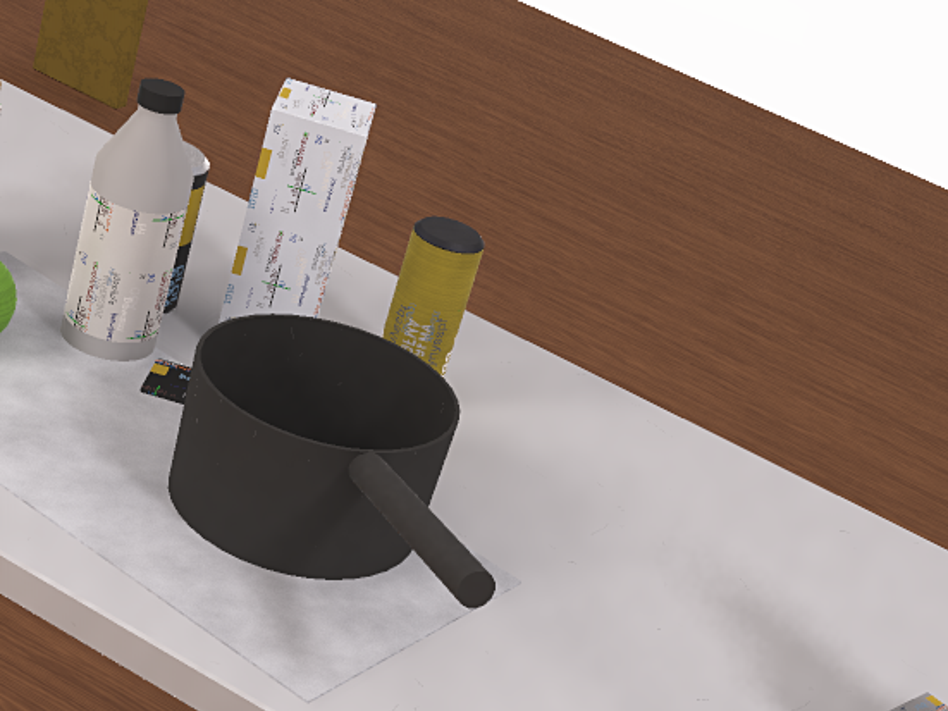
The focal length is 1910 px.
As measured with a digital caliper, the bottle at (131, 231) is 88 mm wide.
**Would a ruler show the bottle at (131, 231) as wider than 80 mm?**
yes

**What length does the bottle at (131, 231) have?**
268 mm

